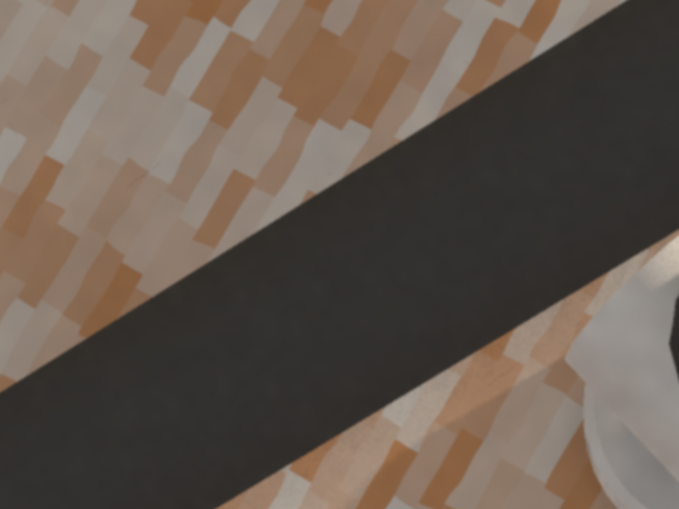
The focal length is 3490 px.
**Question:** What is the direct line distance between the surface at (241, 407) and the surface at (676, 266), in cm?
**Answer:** 28.6 cm

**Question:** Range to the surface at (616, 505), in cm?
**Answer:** 130.5 cm

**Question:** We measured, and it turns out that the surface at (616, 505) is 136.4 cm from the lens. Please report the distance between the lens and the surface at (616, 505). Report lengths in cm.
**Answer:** 136.4 cm

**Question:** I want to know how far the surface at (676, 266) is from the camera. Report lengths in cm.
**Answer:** 124.6 cm

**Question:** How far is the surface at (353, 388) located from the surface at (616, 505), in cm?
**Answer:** 39.5 cm

